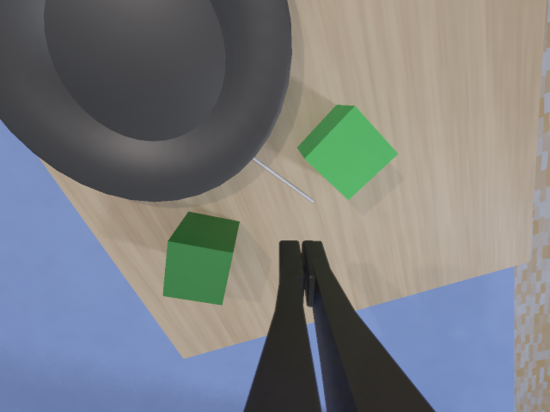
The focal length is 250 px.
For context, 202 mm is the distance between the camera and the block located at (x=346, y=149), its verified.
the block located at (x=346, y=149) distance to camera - 202 mm.
